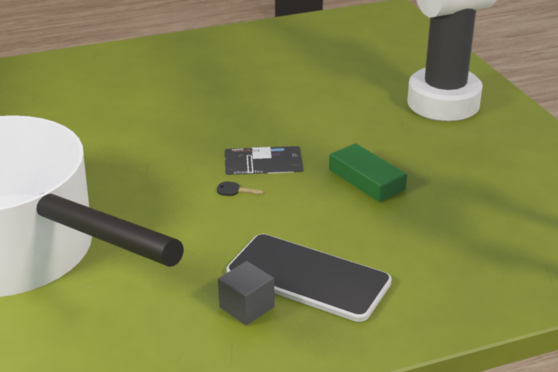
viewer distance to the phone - 33.3 inches
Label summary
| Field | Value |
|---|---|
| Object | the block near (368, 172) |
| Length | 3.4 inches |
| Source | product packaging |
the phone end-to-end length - 5.7 inches
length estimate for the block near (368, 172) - 3.4 inches
